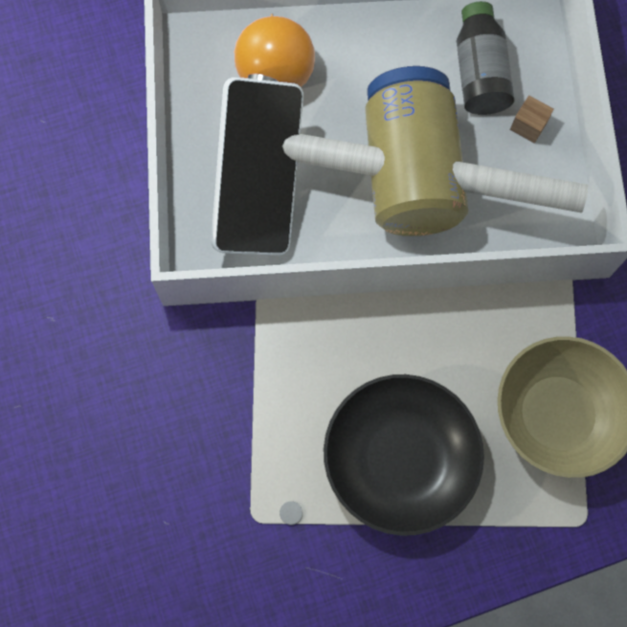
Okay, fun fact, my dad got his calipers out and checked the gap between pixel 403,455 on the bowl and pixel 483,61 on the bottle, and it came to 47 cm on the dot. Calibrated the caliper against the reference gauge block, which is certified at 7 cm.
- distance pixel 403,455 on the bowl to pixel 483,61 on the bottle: 47 cm
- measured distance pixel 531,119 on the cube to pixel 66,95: 57 cm
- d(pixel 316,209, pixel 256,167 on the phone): 11 cm
